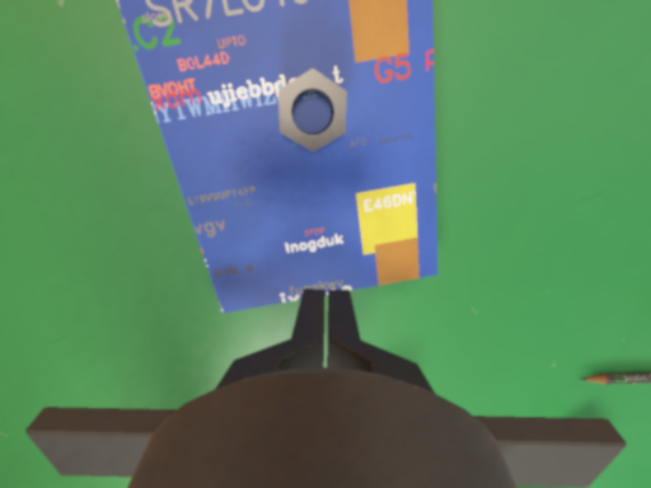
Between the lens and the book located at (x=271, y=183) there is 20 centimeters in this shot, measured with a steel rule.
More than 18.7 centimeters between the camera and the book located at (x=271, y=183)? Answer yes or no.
Yes.

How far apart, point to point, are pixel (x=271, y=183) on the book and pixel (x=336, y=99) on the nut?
6.4 centimeters.

